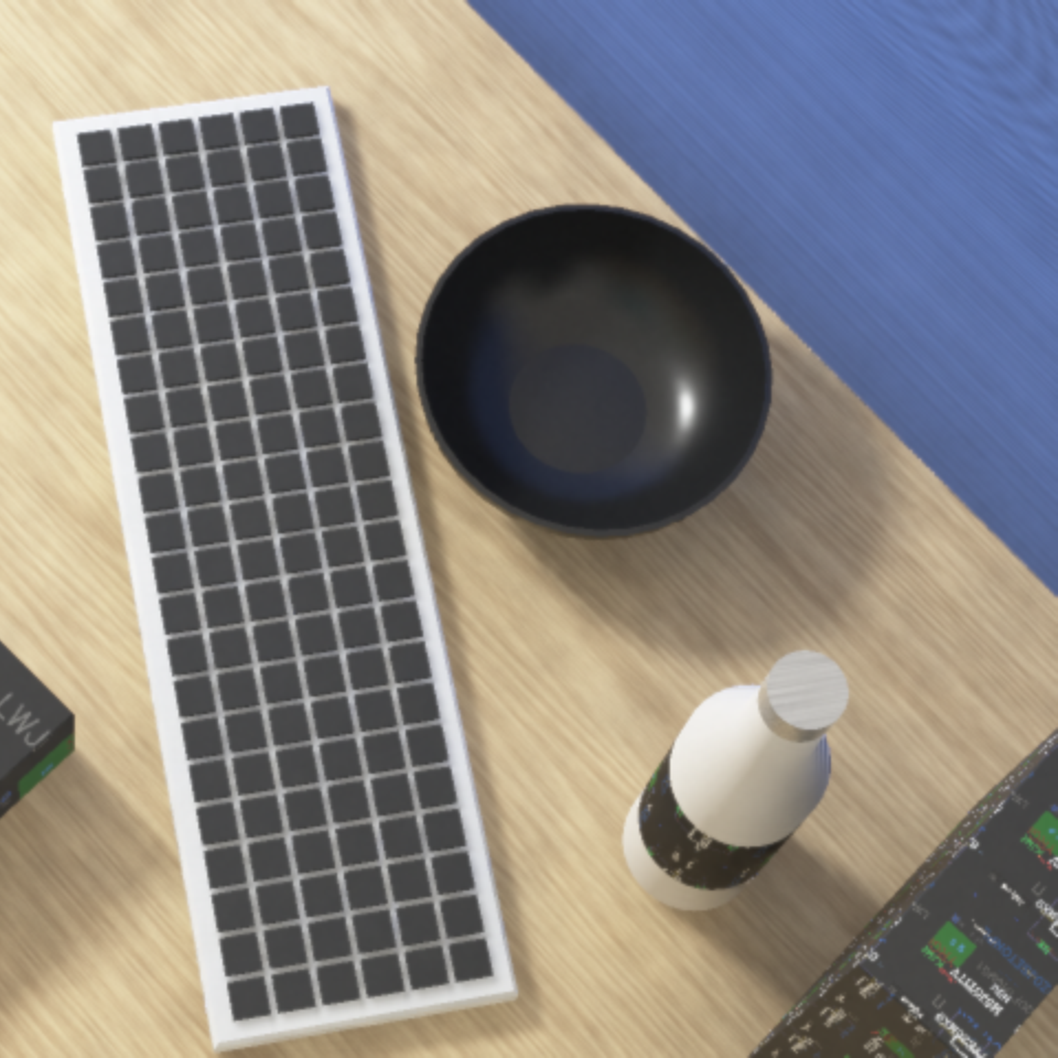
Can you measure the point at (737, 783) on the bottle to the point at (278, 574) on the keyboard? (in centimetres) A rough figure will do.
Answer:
26
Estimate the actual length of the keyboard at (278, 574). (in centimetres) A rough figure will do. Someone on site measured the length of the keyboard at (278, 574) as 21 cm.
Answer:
21
